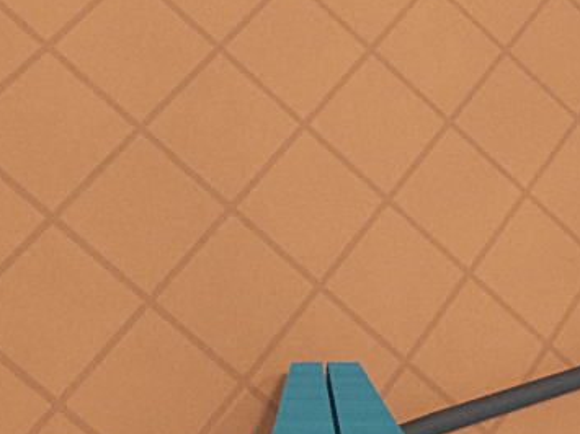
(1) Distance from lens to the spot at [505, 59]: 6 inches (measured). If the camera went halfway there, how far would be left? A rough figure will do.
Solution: 3 inches.
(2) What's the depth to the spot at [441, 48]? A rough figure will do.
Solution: 6 inches.
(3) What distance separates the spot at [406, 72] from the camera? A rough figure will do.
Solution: 6 inches.
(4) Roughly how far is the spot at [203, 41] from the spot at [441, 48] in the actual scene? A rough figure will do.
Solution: 2 inches.
